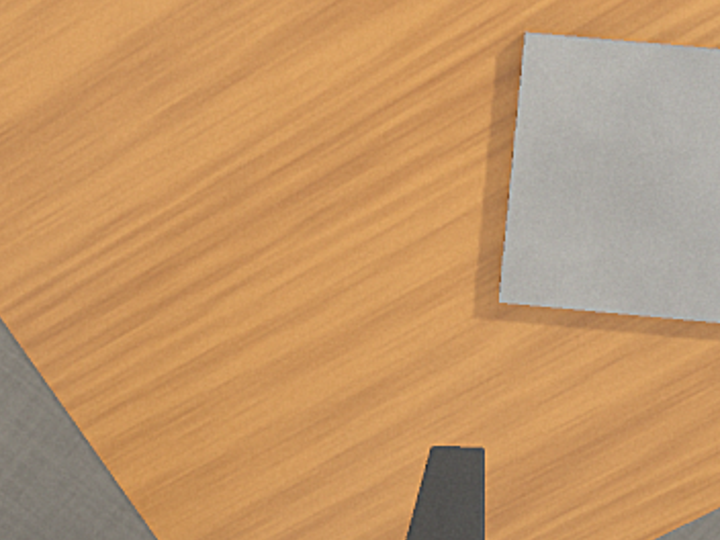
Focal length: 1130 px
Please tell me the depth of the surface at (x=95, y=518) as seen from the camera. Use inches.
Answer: 19.6
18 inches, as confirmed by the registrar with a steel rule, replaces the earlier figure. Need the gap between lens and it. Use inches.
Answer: 18
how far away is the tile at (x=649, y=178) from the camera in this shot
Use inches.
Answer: 15.1
